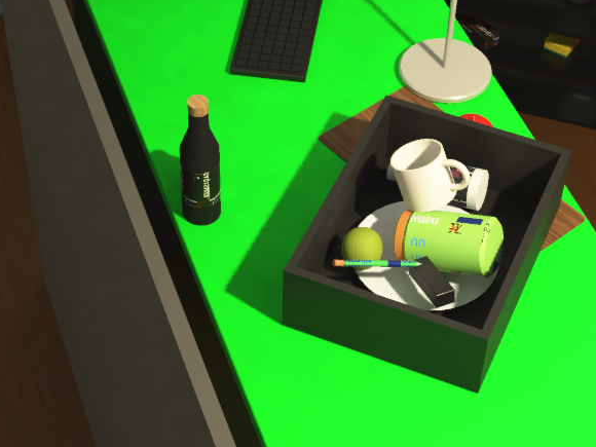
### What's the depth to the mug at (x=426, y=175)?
Estimated at 2.15 m.

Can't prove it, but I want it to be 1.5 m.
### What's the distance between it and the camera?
Close to 2.15 m.

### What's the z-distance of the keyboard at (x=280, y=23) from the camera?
Estimated at 2.61 m.

